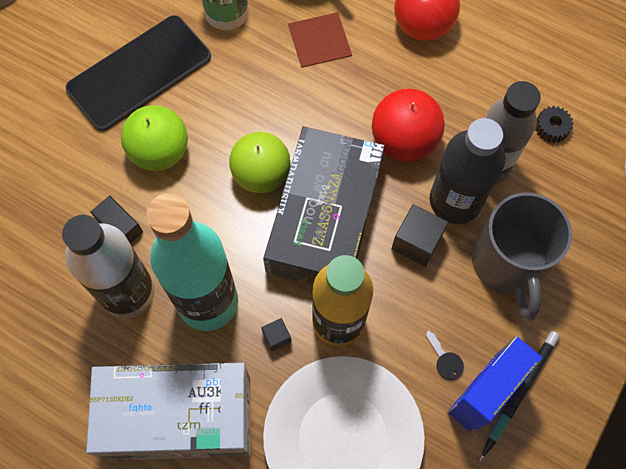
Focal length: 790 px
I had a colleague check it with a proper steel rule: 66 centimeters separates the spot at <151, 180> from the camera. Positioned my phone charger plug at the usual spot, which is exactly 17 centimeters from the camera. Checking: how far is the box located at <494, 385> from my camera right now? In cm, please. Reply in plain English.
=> 53.3 centimeters from the camera.
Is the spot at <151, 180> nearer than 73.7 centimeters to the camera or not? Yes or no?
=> yes
